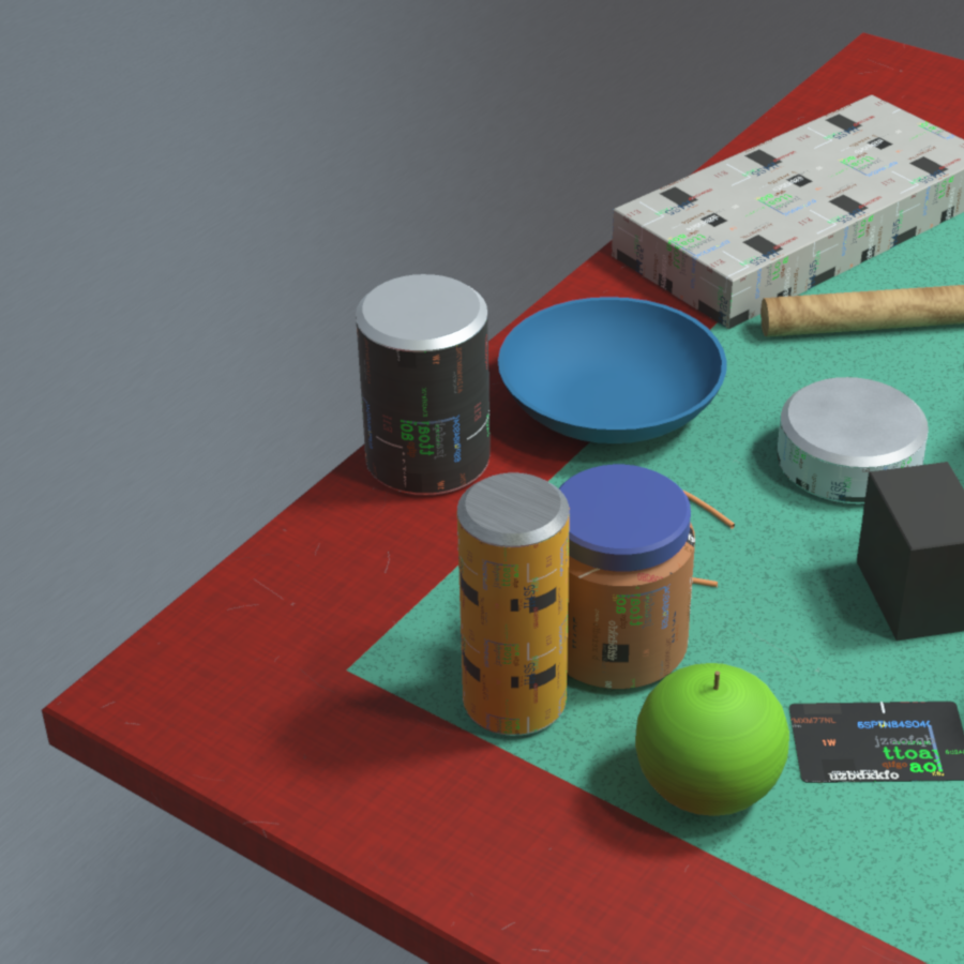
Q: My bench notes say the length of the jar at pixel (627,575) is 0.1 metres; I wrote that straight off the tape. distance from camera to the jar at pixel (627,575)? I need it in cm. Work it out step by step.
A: Actual span ≈ 10.0 cm (given)
Edge pixels: (625, 465), (634, 687)
Span in pixels = √((634 - 625)² + (687 - 465)²) = 222 px
Focal length ≈ 1940 px
Distance from the camera = focal length · actual span / span in pixels = 1940 · 10.0 / 222 = 87.4 cm
